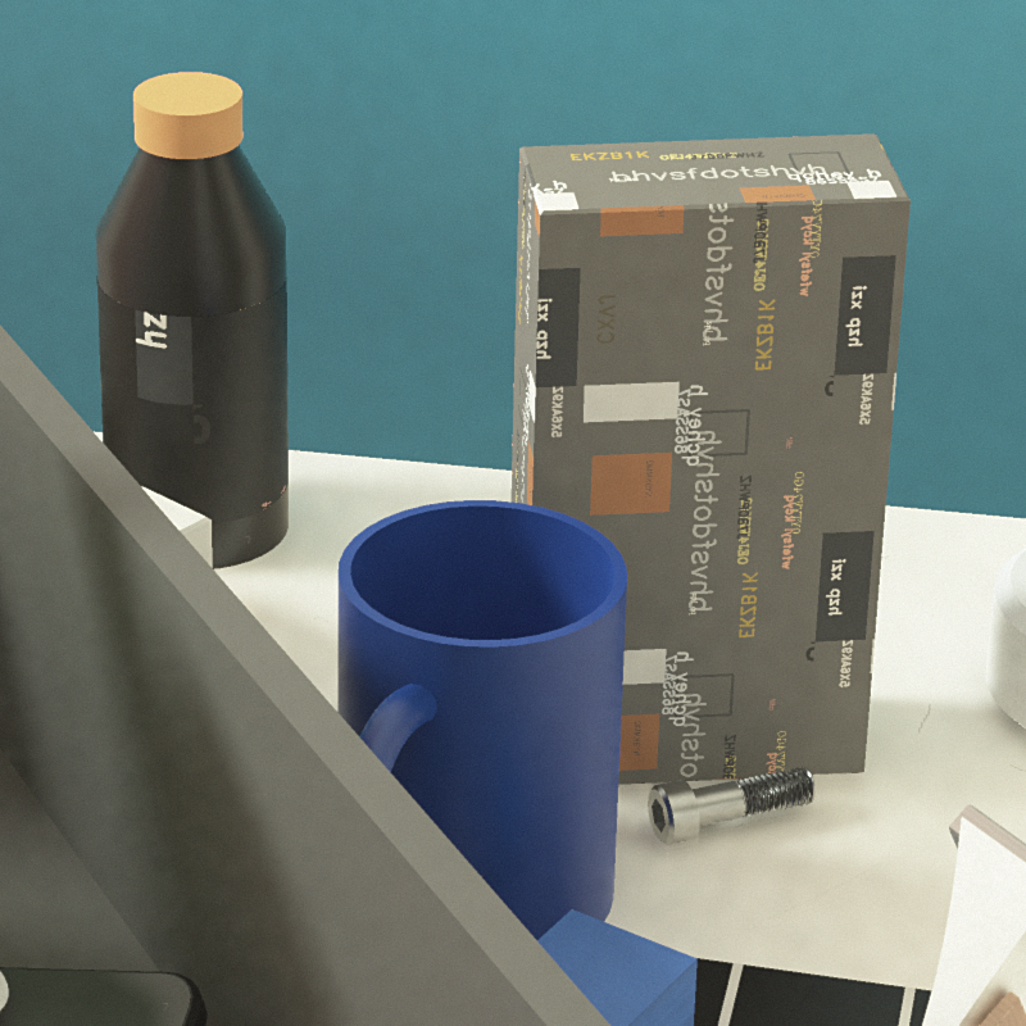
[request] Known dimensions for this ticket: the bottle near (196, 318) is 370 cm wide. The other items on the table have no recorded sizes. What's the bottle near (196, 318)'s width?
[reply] Roughly 5.3 cm. The 370 cm figure must have the wrong number or unit.
